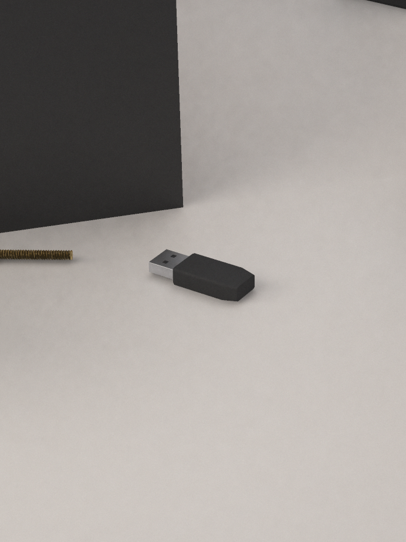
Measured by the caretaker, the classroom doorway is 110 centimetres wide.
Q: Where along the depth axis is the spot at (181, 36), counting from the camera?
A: roughly 79.5 centimetres
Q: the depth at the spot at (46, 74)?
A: roughly 58.3 centimetres
